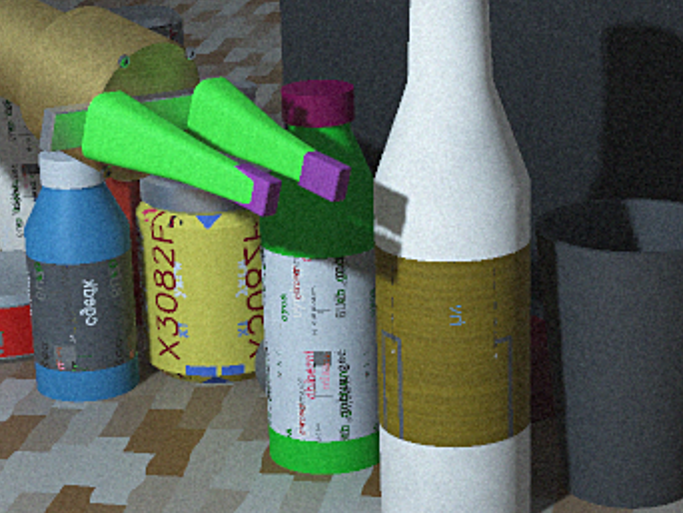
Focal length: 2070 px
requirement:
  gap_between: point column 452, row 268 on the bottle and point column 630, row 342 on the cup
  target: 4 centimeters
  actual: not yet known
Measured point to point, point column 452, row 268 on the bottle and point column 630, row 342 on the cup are 8 centimeters apart.
